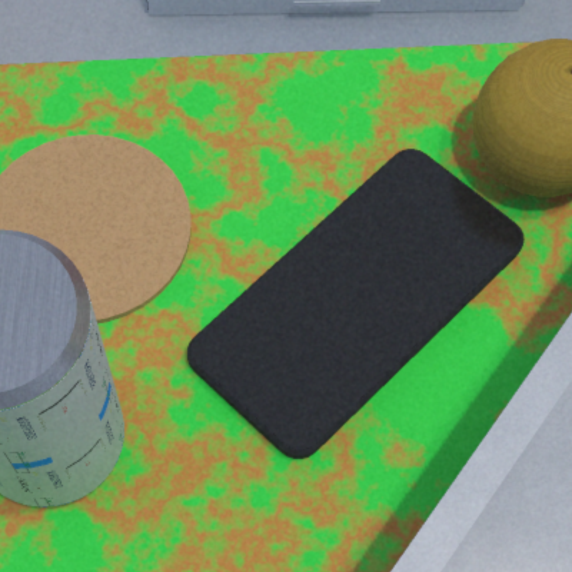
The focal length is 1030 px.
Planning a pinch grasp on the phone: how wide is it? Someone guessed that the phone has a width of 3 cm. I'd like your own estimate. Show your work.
Depth ≈ 45.6 cm
Endpoints: (300, 241), (413, 357)
Size in pixels = √((413 - 300)² + (357 - 241)²) = 162 px
True size = depth · size in pixels / focal length = 45.6 · 162 / 1030 = 7.2 cm
